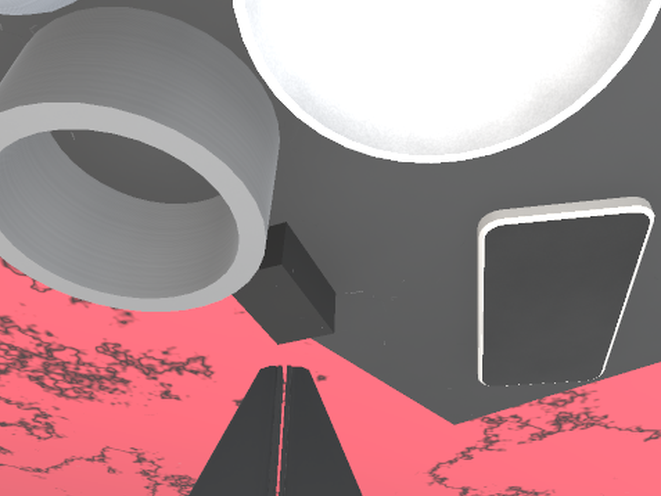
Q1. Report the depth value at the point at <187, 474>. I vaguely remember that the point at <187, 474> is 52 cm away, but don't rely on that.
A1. Approximately 49.1 cm

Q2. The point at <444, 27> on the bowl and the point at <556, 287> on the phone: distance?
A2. Approximately 13.9 cm

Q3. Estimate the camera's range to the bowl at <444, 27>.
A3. Approximately 17.9 cm

